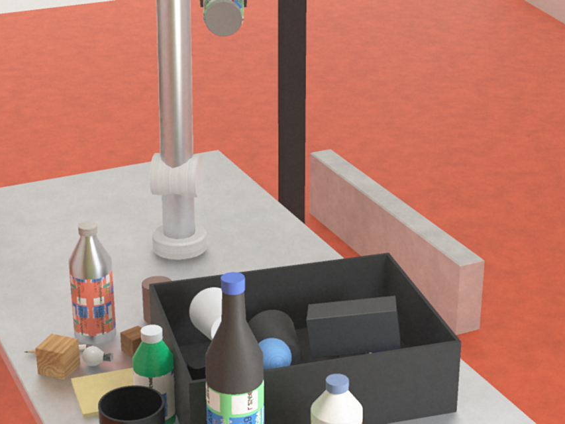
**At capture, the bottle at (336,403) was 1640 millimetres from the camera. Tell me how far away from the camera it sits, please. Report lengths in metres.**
The scene depth at the bottle at (336,403) is 1.64 m.

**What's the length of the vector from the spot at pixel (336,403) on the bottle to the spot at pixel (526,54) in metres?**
The Euclidean distance from the spot at pixel (336,403) on the bottle to the spot at pixel (526,54) measures 4.12 m.

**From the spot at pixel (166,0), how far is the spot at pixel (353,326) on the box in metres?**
Measured point to point, the spot at pixel (353,326) on the box and the spot at pixel (166,0) are 0.67 m apart.

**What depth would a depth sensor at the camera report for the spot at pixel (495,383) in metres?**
The depth of the spot at pixel (495,383) is 3.07 m.

